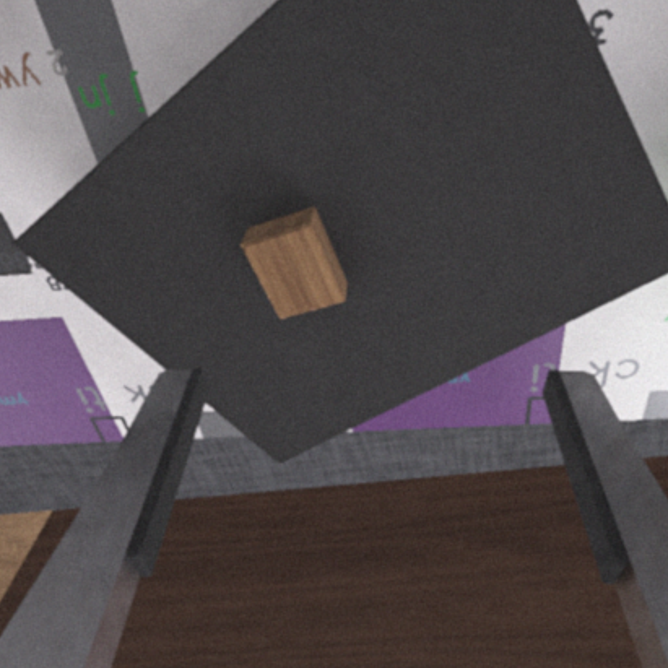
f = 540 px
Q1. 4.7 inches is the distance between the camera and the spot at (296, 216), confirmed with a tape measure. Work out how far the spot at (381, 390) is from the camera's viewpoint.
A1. 6.1 inches

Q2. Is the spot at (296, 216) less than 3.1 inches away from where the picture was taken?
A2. no

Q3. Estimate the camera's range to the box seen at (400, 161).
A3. 4.5 inches

